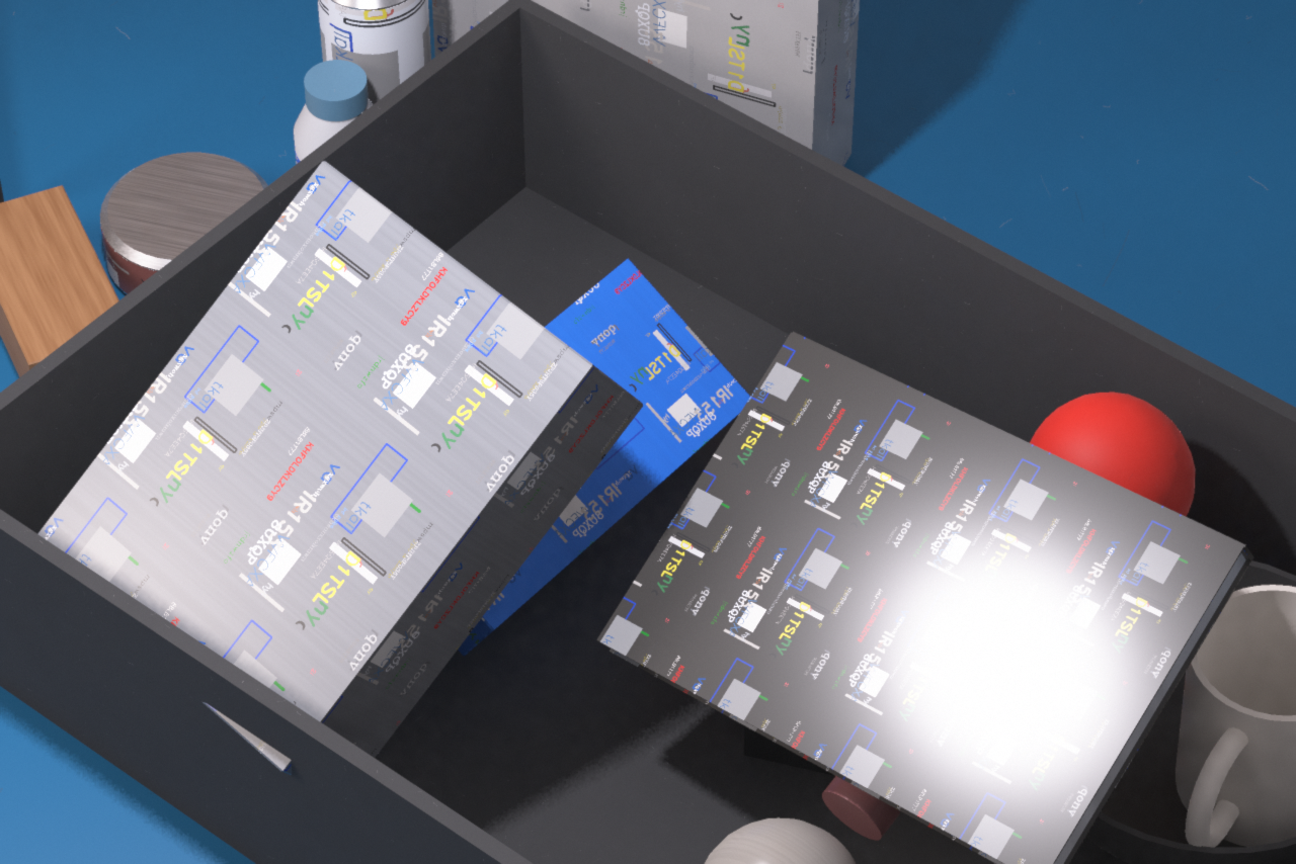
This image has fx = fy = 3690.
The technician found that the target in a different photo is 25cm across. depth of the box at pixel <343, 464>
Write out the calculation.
Actual size ≈ 17.2 cm
Edges: (181, 347), (502, 591)
Apparent size = √((502 − 181)² + (591 − 347)²) = 403 px
Depth = focal length × actual size ÷ apparent size = 3690 × 17.2 ÷ 403 = 157.5 cm
